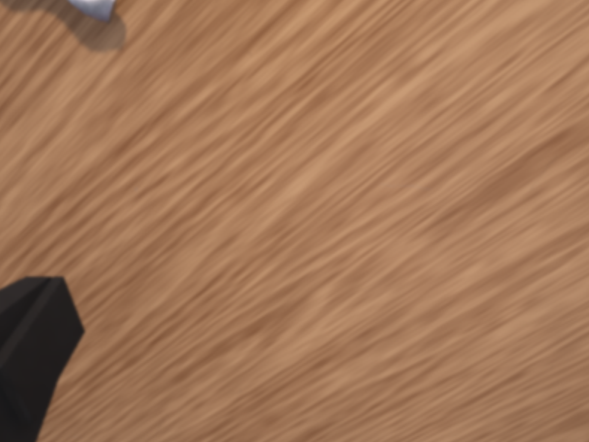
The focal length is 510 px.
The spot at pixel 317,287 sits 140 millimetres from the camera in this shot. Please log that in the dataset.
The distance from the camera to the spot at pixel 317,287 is 140 millimetres.
